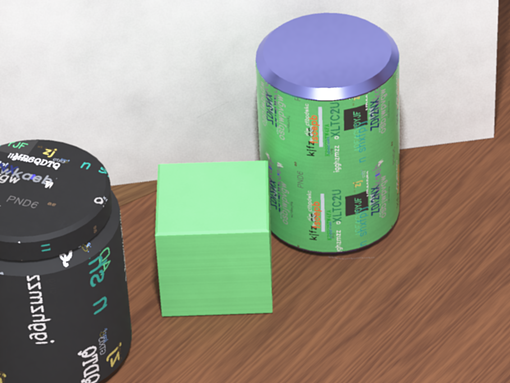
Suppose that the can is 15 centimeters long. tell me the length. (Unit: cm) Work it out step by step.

Actual span ≈ 15.0 cm, as given
There's nothing to calculate: the length is 15.0 cm.
